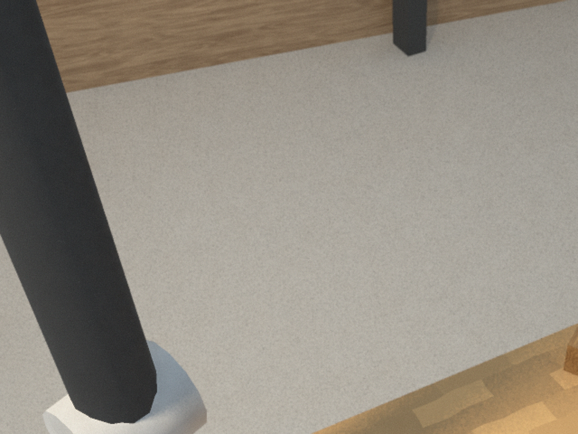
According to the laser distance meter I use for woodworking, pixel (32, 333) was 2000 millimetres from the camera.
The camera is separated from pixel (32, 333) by 2000 millimetres.
